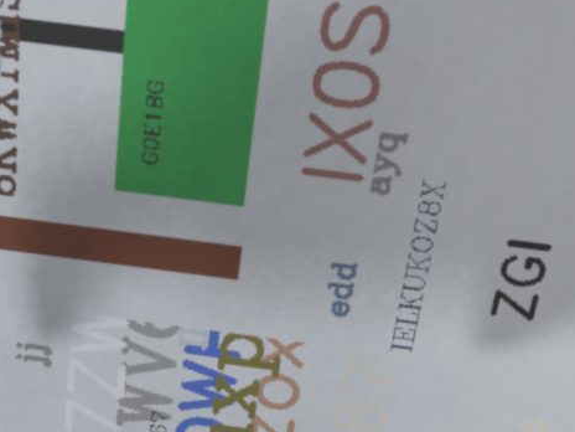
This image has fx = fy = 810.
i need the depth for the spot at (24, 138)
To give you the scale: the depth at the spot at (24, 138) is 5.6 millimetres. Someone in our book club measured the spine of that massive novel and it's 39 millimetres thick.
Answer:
That 5.6 millimetres doesn't fit this picture. I'd estimate 159 millimetres.
